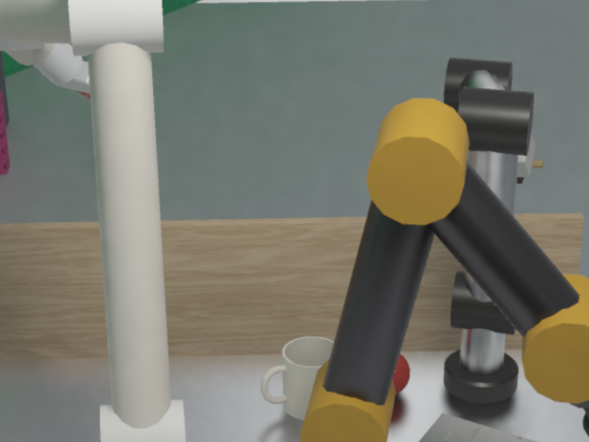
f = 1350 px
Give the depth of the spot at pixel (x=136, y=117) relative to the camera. About 1.5m.
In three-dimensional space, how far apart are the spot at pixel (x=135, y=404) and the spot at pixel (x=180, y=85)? About 3.65m.
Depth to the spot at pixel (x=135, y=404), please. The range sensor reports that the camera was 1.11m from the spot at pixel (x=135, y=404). 1.11m.
